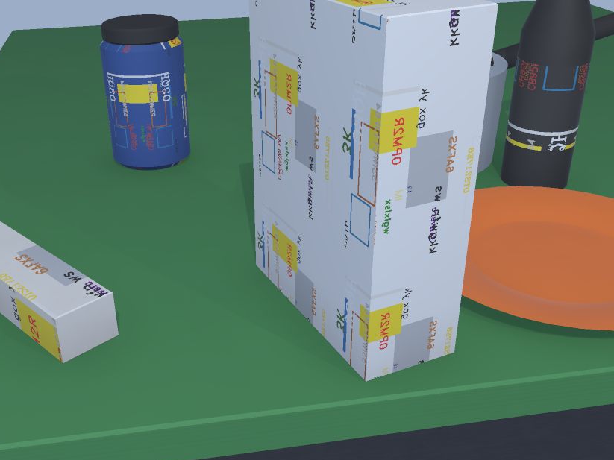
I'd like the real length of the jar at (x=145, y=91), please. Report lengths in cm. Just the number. 15.1
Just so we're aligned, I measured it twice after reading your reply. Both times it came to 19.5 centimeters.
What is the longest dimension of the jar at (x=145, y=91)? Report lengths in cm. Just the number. 19.5
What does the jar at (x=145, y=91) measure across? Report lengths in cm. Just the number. 9.9
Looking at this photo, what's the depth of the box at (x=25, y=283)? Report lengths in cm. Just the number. 61.7
